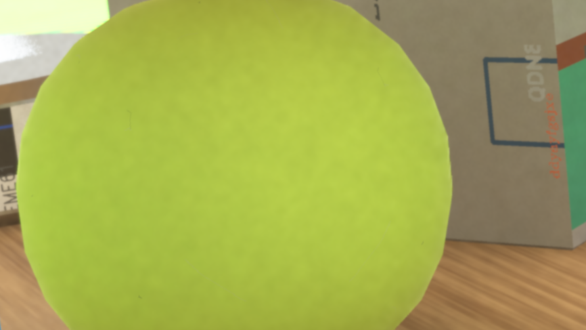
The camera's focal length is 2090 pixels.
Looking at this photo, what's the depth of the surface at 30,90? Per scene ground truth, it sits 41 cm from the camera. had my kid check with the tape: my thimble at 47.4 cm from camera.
41 cm
